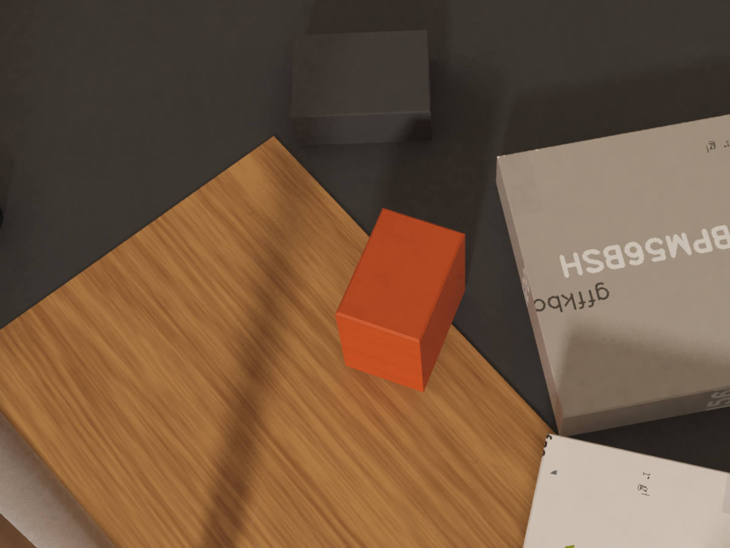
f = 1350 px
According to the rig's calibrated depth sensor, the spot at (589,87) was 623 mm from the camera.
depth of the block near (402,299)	521 mm
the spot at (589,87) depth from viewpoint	623 mm
